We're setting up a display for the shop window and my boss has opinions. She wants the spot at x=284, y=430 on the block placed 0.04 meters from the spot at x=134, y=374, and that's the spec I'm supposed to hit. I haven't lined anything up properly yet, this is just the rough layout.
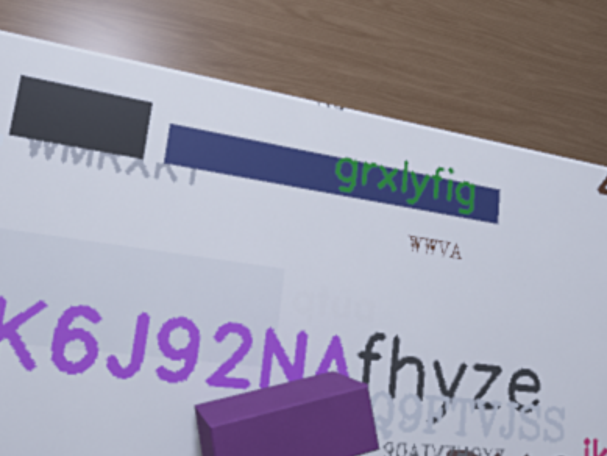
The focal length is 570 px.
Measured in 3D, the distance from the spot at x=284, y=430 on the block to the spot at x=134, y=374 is 0.059 meters.
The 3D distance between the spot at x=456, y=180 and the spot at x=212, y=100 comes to 0.114 meters.
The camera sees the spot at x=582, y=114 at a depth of 1.375 meters.
